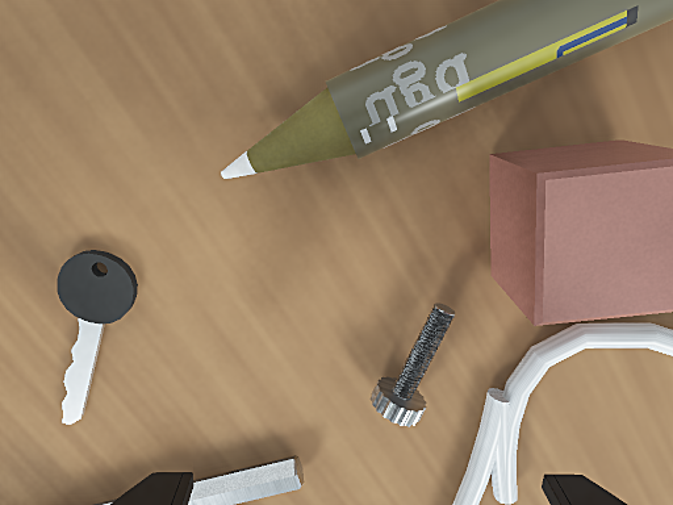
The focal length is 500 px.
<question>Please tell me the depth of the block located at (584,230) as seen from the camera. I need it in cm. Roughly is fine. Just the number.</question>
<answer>9</answer>
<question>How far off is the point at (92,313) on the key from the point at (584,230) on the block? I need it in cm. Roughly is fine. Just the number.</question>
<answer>12</answer>
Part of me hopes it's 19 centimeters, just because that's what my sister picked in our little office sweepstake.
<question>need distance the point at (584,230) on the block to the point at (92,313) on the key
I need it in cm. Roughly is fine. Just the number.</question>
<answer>12</answer>
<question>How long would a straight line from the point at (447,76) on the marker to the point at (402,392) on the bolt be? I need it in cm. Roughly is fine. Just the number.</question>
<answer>8</answer>
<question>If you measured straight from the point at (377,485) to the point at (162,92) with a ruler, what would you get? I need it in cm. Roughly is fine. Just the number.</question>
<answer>13</answer>
